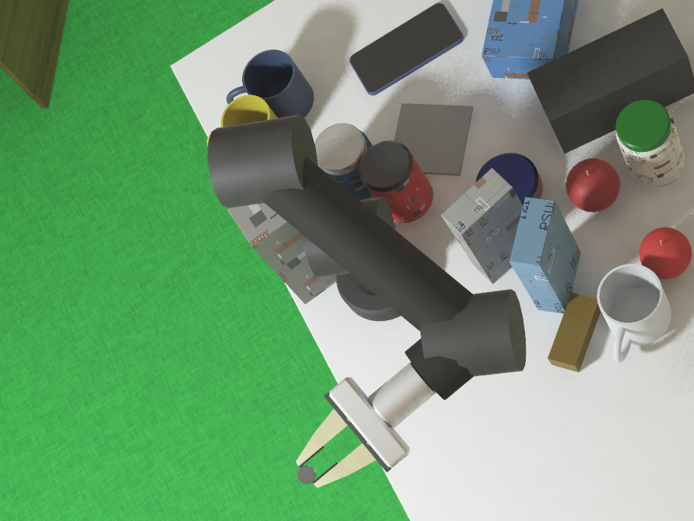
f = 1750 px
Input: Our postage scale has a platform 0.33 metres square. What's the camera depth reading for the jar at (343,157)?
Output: 2.33 metres
